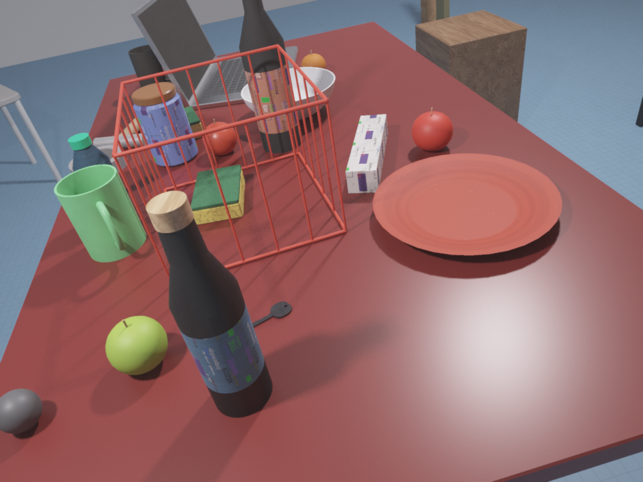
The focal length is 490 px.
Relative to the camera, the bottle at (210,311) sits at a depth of 38.9 cm.
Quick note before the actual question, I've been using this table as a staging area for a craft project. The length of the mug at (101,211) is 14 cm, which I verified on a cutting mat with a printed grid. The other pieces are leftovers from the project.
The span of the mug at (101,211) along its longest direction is 14 cm.
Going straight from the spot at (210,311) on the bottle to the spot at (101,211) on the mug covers 33.4 cm.
